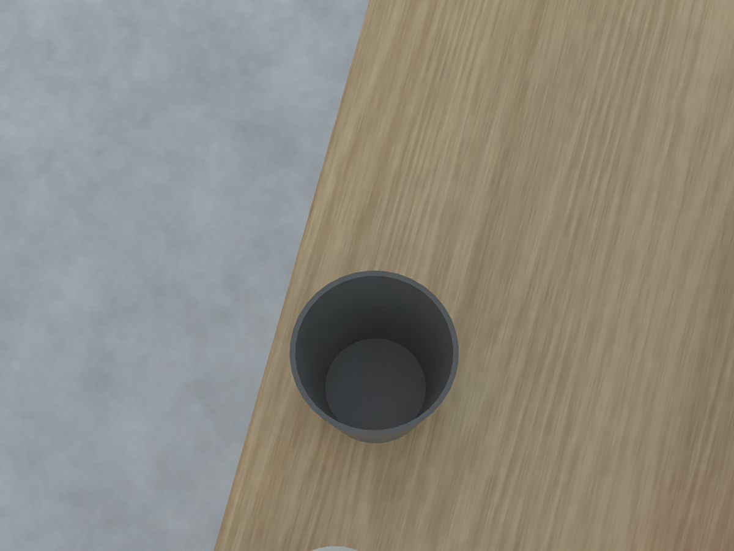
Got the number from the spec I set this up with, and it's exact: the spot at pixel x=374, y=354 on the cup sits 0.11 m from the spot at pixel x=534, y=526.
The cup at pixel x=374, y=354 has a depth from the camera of 1.11 m.
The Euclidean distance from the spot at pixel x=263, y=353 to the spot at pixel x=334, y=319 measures 0.67 m.
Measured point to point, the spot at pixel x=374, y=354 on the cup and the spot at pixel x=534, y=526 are 0.11 m apart.
